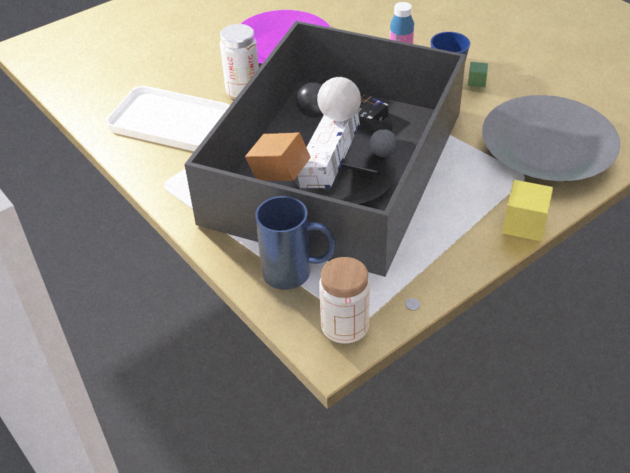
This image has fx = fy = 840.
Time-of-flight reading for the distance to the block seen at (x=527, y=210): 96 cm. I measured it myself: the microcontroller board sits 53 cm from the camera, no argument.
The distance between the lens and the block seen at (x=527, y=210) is 96 cm.
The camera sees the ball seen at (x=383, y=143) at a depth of 102 cm.
